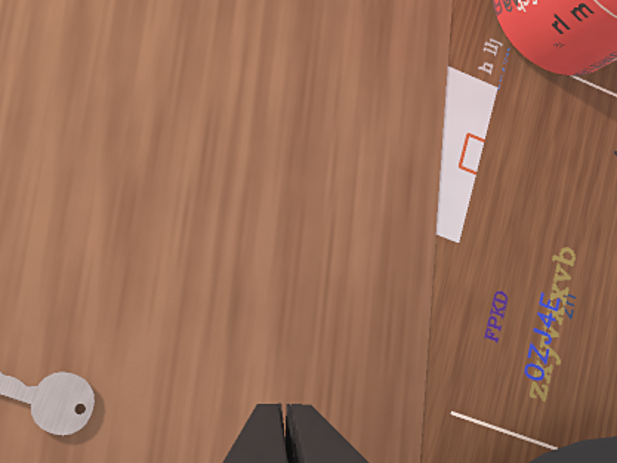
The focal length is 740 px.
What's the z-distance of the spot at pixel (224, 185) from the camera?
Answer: around 302 mm
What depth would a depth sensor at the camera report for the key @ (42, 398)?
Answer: around 264 mm
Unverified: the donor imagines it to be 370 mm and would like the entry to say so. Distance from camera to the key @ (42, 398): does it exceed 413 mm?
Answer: no
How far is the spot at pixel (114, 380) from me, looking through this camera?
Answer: around 276 mm
